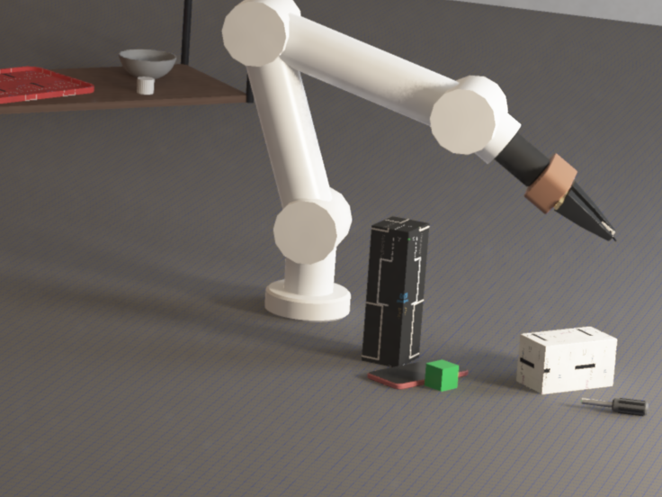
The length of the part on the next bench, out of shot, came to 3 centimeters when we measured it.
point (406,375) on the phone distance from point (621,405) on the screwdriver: 33 centimeters
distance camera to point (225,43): 517 centimeters
